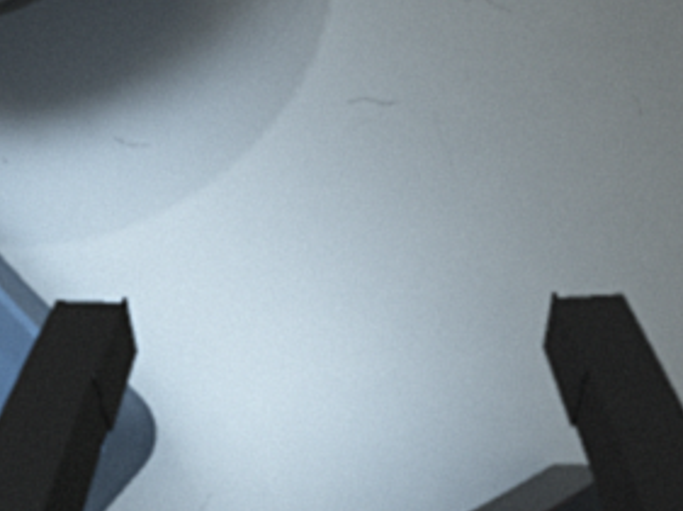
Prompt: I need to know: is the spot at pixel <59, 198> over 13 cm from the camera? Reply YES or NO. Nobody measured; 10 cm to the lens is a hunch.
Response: YES

